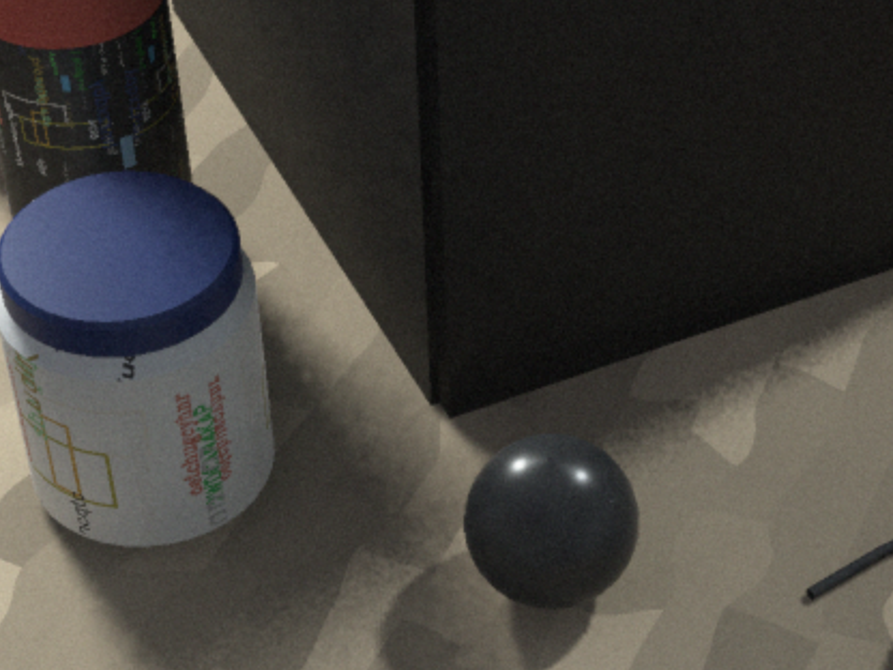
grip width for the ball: 56mm
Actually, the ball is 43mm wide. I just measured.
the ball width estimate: 43mm
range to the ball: 561mm
